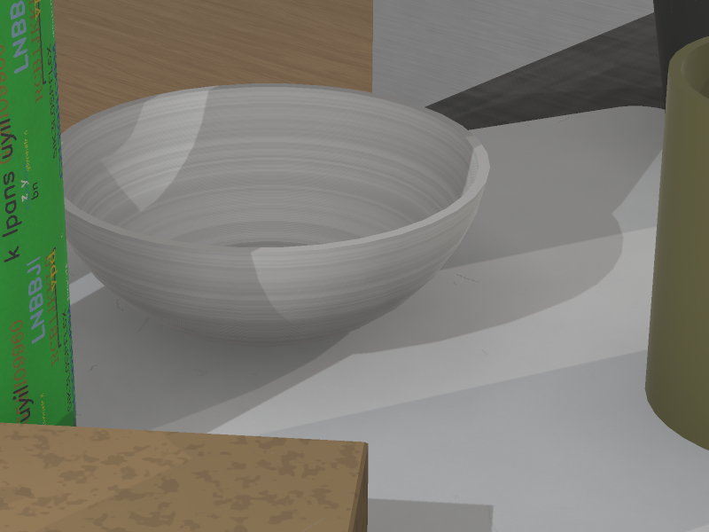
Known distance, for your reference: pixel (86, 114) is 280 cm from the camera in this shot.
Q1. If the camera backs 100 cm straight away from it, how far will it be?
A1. 380 cm.

